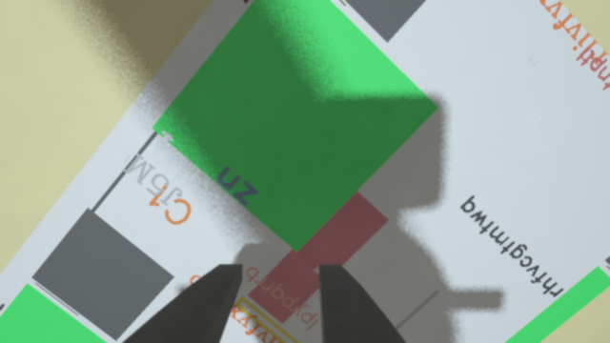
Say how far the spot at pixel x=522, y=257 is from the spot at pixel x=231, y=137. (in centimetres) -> About 13.9 centimetres.
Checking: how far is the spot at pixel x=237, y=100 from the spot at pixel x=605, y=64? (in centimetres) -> About 14.8 centimetres.
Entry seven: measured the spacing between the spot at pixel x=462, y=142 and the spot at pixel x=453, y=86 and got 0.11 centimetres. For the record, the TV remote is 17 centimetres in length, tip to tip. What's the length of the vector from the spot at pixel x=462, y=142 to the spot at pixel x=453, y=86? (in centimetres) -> Roughly 2.4 centimetres. The 0.11 centimetres figure must have the wrong number or unit.
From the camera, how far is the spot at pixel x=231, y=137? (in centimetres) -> About 13.7 centimetres.
